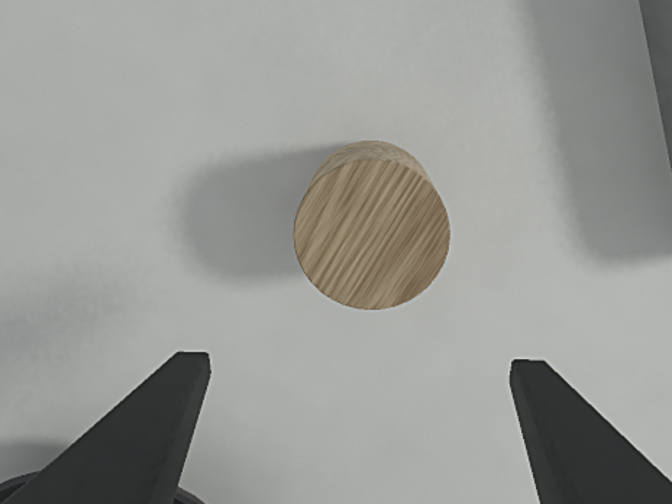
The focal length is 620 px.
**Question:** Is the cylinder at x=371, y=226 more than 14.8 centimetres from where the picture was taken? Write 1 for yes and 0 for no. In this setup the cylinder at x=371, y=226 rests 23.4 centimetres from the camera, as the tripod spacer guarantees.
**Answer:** 1.

